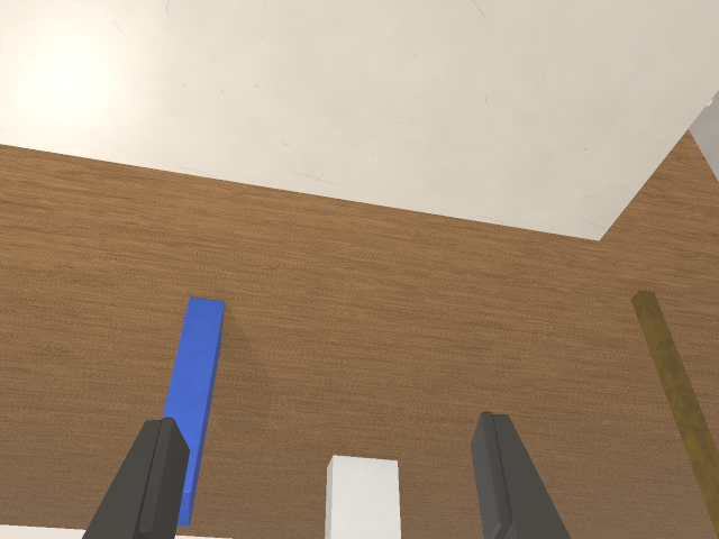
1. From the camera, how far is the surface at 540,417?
around 266.2 centimetres
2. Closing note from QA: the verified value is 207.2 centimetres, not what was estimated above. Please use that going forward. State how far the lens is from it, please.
207.2 centimetres
